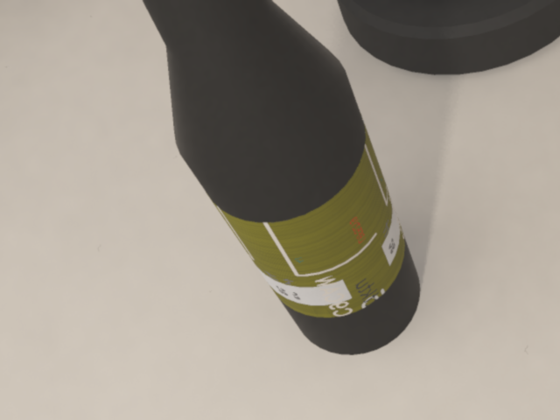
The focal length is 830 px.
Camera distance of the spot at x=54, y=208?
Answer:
about 46 centimeters
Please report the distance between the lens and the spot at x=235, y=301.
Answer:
about 40 centimeters
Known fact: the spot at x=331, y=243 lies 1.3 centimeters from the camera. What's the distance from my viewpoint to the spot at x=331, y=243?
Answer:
Roughly 29 centimeters. The 1.3 centimeters figure must have the wrong number or unit.
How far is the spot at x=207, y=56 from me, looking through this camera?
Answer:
about 23 centimeters
